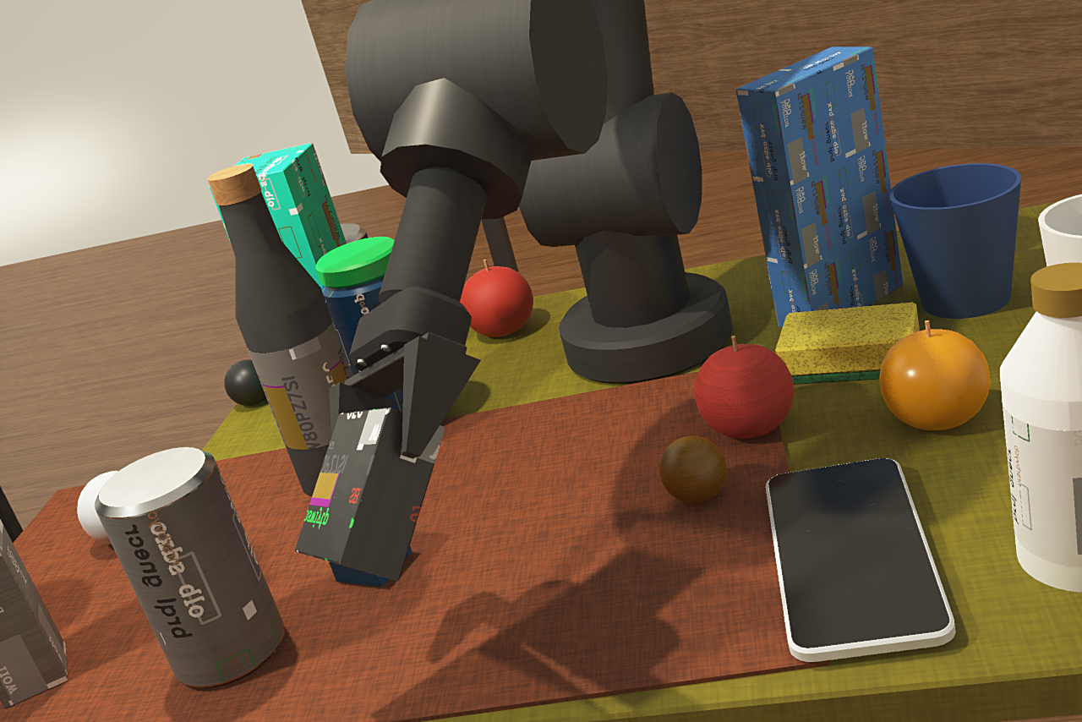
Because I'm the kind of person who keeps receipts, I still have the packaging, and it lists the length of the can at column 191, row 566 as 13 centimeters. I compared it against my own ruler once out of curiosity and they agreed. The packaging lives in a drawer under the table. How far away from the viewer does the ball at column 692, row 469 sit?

66.1 centimeters.

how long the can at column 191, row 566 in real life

13 centimeters.

